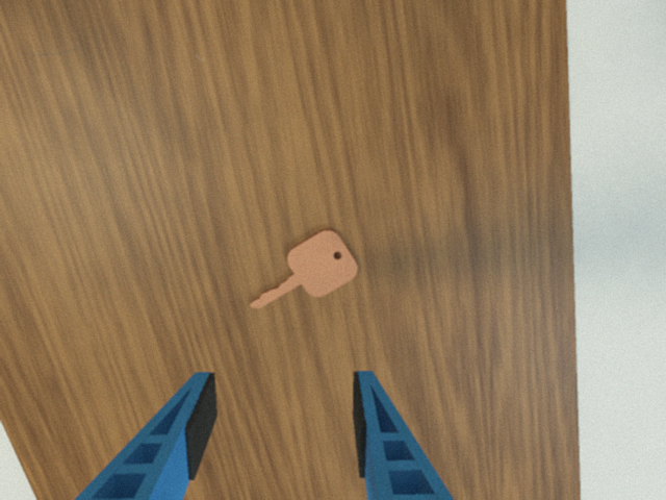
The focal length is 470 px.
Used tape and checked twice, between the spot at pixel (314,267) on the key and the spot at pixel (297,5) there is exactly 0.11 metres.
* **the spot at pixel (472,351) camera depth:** 0.235 metres
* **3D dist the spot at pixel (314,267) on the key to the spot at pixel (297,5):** 0.11 metres
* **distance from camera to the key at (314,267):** 0.218 metres
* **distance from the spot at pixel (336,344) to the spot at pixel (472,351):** 0.068 metres
